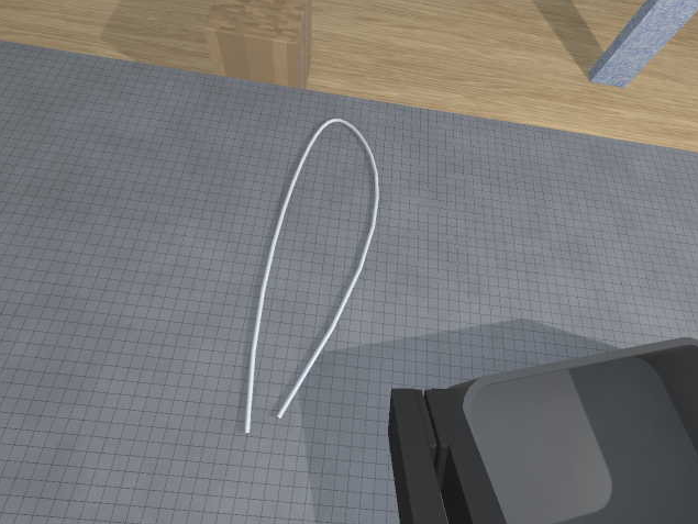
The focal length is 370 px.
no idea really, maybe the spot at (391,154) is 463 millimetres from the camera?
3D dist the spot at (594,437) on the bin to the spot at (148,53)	1847 millimetres
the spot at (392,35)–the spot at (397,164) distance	1587 millimetres
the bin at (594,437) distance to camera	334 millimetres
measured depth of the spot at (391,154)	443 millimetres
